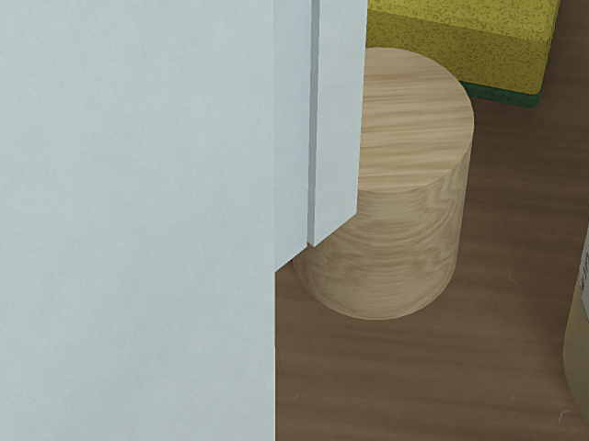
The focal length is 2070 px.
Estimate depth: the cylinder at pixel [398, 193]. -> approximately 54.5 cm
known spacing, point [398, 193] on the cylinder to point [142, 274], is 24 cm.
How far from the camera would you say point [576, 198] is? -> approximately 63 cm
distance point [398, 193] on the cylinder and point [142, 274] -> 24 cm
